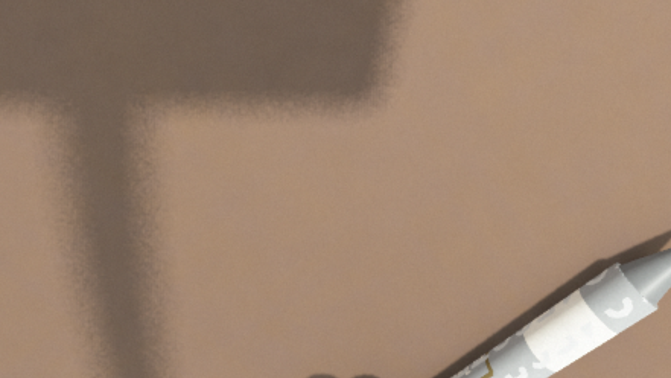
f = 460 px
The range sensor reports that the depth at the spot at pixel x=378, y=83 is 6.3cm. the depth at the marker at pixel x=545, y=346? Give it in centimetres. about 7.5cm
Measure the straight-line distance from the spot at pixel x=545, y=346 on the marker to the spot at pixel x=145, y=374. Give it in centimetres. about 7.9cm
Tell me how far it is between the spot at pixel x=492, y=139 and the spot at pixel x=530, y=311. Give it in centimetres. about 3.6cm
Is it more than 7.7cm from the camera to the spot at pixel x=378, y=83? nope
